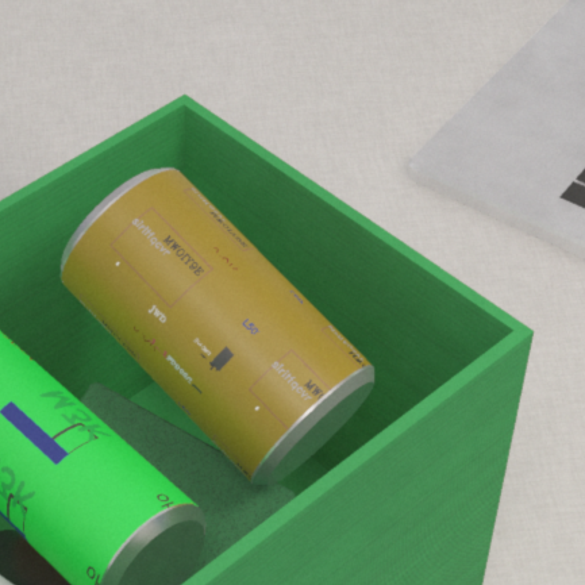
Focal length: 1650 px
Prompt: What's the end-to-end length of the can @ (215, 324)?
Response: 130 mm

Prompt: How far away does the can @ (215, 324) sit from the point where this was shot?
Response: 629 mm

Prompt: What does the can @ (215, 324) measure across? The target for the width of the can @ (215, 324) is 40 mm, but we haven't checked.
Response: 64 mm

